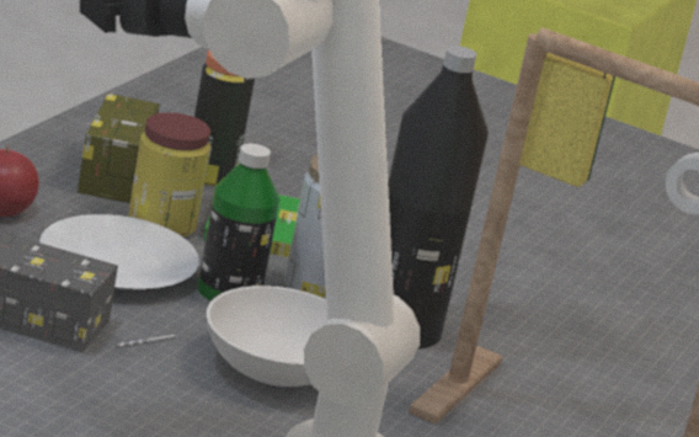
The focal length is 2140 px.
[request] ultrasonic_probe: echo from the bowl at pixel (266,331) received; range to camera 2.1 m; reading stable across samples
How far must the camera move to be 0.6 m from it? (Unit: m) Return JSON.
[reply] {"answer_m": 1.5}
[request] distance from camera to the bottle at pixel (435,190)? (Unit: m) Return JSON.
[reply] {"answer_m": 2.07}
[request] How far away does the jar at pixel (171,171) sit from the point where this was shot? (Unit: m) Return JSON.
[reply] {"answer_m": 2.23}
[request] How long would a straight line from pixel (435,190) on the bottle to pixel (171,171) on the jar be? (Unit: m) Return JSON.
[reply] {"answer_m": 0.31}
